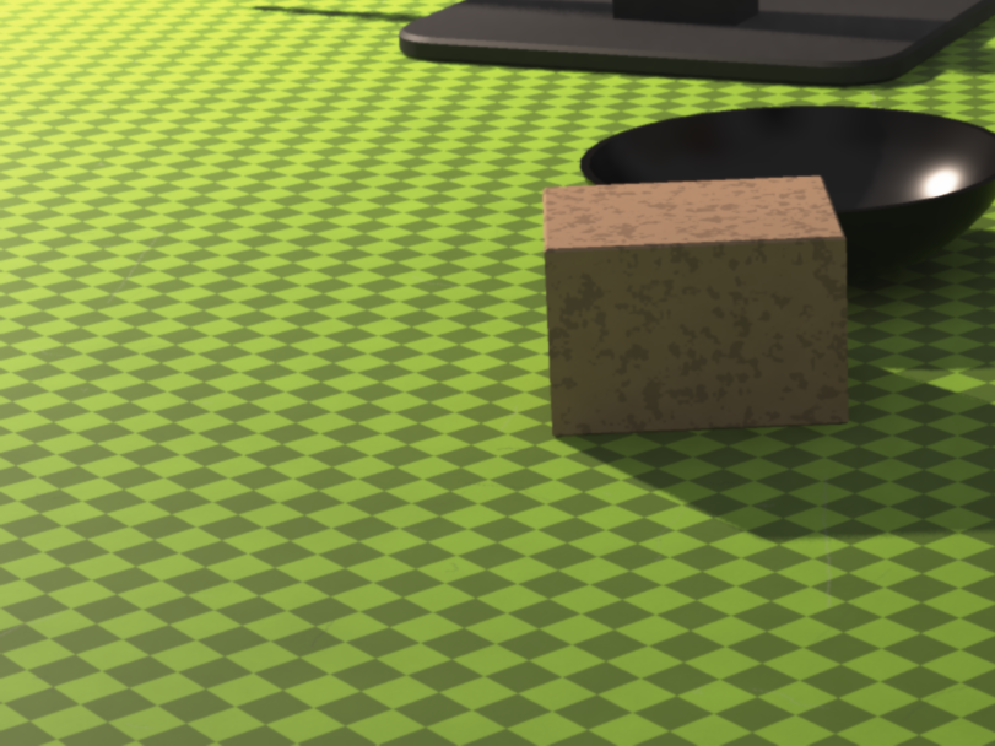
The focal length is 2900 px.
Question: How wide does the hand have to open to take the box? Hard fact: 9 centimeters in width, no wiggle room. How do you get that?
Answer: Actual size = 9.0 cm (as stated)
No estimate is needed, so the answer is 9.0 cm.
